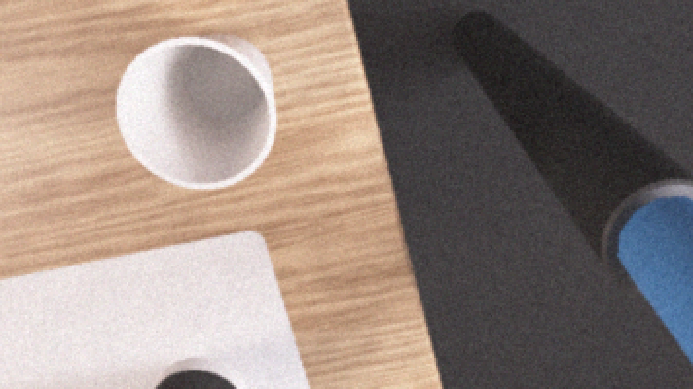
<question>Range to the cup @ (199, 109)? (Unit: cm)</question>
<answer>43.4 cm</answer>
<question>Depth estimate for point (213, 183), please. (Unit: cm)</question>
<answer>37 cm</answer>
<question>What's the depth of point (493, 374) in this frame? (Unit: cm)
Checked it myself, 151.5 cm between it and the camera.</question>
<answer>151.5 cm</answer>
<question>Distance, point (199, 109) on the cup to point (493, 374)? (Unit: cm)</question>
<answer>123.9 cm</answer>
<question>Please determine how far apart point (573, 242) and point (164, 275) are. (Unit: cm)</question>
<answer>106.8 cm</answer>
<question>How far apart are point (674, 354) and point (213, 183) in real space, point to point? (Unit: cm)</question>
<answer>142.6 cm</answer>
